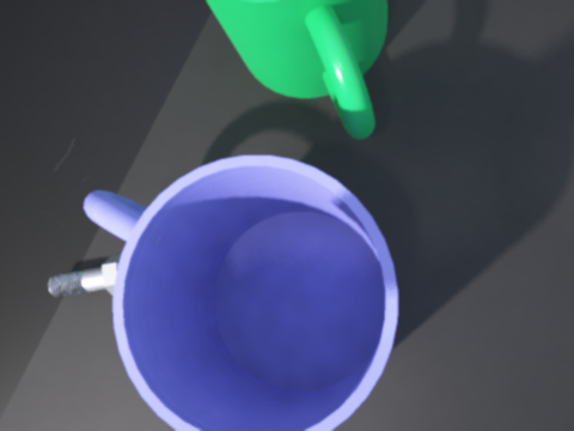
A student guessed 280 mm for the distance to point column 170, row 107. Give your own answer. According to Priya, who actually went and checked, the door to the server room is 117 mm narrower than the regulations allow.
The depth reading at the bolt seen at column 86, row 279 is 224 mm.
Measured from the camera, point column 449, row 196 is 212 mm away.
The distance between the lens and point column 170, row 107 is 244 mm.
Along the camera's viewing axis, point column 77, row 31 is 261 mm out.
